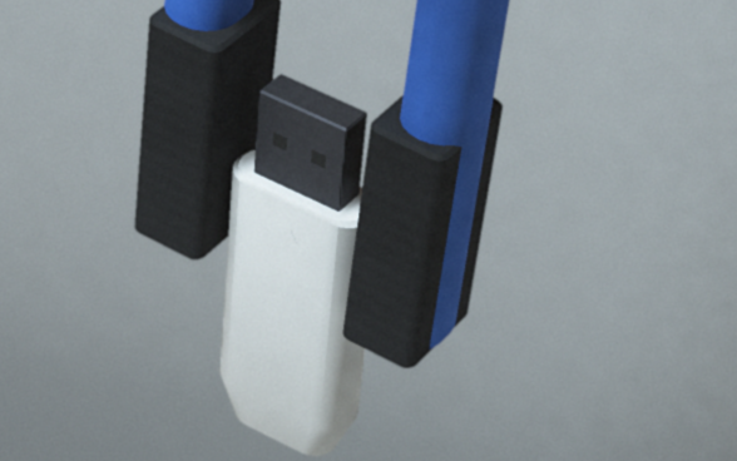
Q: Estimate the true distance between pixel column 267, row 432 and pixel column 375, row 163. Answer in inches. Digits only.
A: 2.1
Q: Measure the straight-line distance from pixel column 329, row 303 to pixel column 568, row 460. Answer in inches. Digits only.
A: 11.1
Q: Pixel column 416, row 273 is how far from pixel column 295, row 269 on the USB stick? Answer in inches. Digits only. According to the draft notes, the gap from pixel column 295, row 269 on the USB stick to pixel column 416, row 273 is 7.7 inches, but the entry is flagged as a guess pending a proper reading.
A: 0.8
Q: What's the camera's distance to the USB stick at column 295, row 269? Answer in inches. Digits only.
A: 13.7
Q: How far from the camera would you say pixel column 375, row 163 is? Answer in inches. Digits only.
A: 12.9
